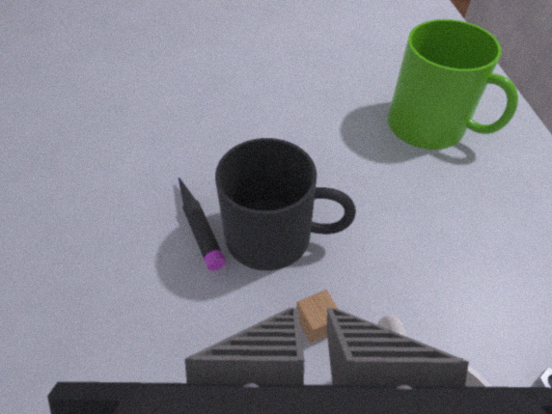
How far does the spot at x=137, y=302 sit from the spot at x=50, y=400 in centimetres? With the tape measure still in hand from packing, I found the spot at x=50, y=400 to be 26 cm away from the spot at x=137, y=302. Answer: 26
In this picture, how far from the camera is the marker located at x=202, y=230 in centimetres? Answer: 35.9
